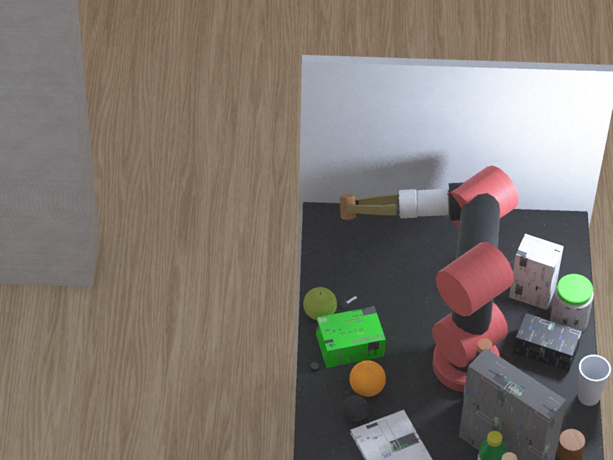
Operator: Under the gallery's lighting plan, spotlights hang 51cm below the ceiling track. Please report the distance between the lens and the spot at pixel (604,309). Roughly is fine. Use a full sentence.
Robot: The camera sees the spot at pixel (604,309) at a depth of 582cm.
